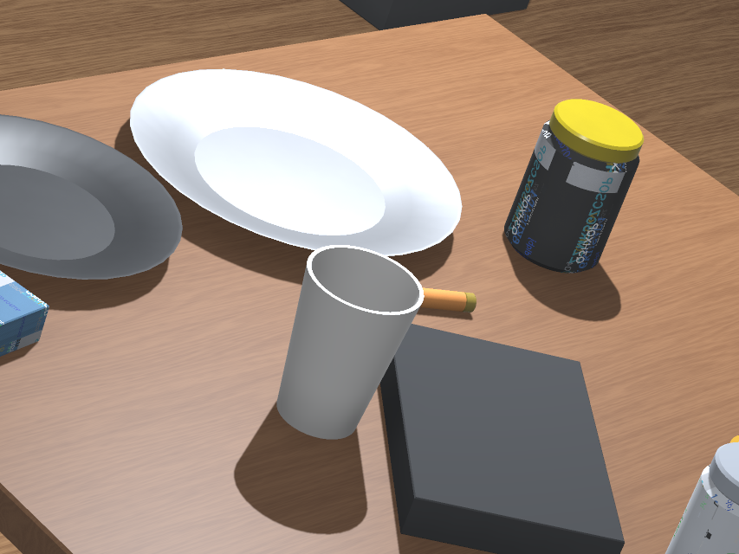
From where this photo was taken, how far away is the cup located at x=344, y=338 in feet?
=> 5.9 feet.
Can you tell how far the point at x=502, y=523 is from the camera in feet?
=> 5.9 feet.
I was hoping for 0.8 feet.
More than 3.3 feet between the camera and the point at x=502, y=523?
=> Yes.
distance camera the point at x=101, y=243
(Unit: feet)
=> 6.5 feet.
